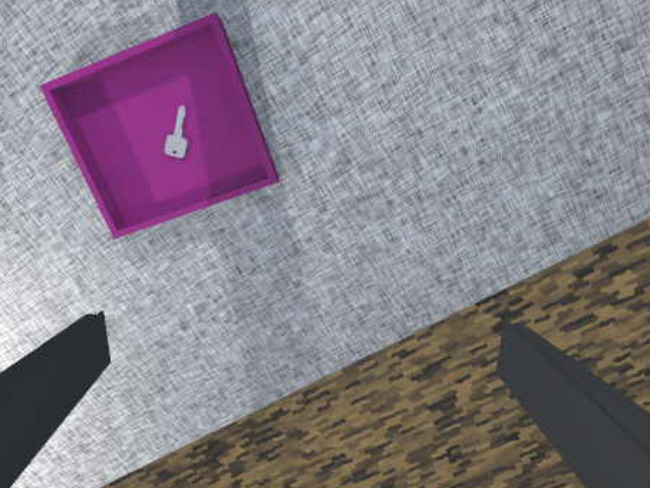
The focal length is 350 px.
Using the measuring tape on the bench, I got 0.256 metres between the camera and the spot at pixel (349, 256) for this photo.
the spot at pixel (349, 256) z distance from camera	0.256 metres
